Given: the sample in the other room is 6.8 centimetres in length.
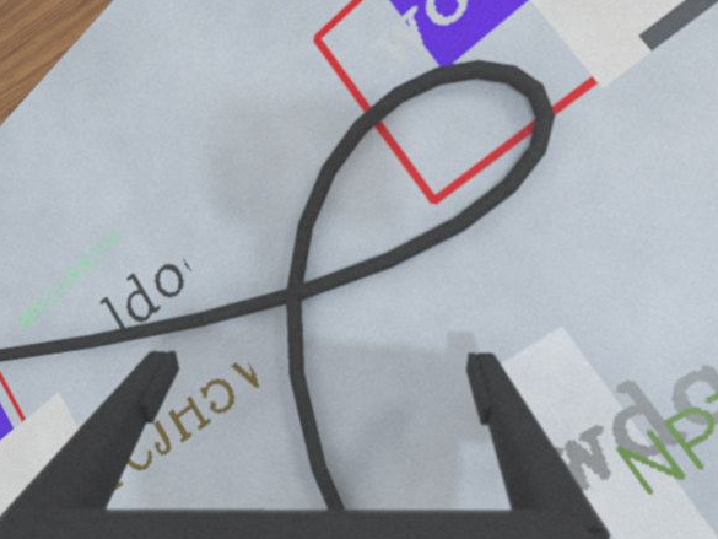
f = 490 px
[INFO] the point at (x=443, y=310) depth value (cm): 15.1
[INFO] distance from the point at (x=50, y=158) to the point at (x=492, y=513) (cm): 20.8
